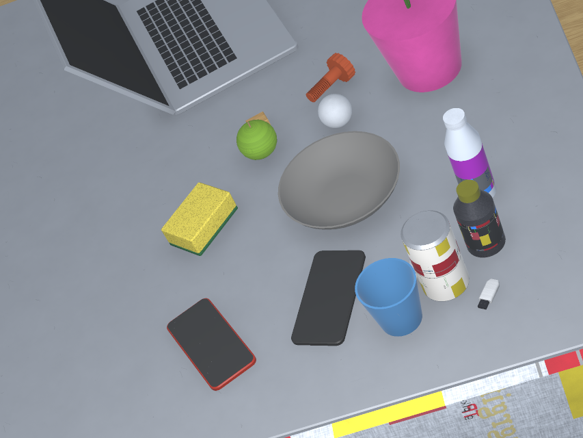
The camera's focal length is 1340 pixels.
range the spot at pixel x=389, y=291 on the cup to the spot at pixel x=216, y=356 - 0.9 ft
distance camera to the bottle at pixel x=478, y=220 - 5.9 ft
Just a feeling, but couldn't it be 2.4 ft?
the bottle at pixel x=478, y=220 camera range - 5.9 ft
